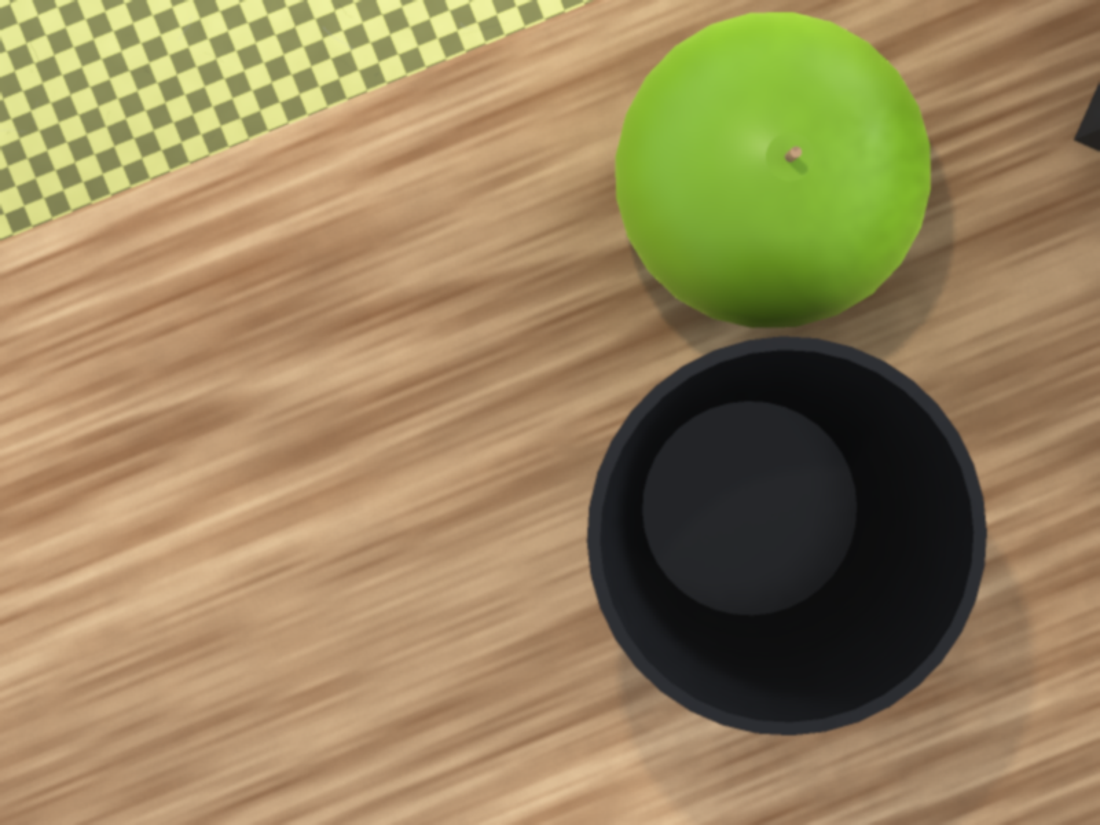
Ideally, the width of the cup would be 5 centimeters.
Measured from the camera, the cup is 50 centimeters away.
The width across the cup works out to 9 centimeters.
